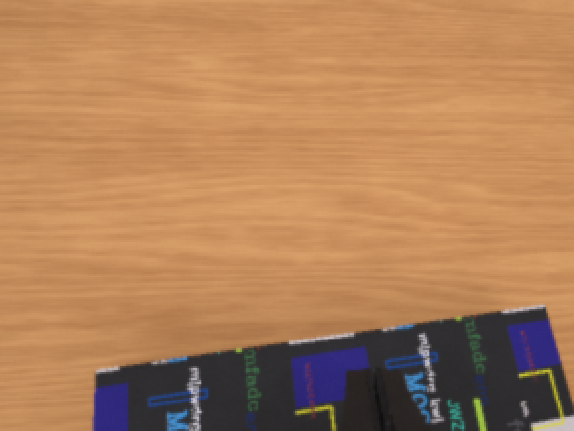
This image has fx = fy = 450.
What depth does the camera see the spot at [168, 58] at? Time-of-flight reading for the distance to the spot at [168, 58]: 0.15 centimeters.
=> It looks closer to 25.2 centimeters, so I'd double-check that 0.15 centimeters.
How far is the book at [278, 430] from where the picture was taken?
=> Its depth is about 17.3 centimeters.
